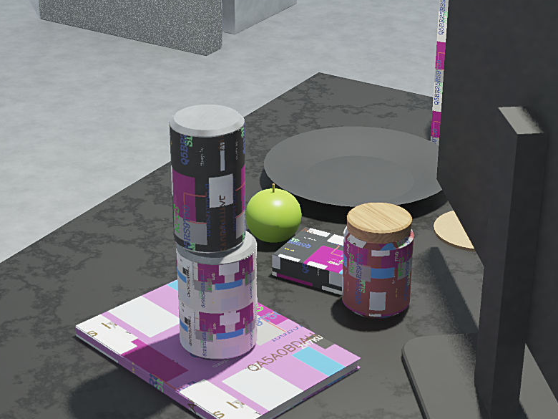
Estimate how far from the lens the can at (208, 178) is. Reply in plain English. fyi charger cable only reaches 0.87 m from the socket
The depth is 1.093 m.
